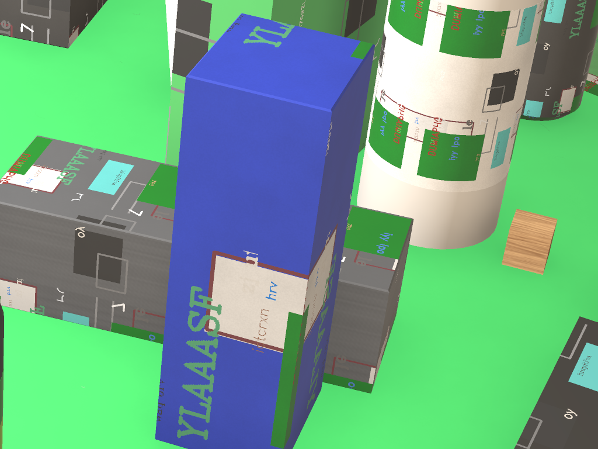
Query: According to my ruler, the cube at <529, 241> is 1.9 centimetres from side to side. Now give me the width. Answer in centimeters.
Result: 1.9 cm.
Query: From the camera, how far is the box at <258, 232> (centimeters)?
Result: 50 cm.
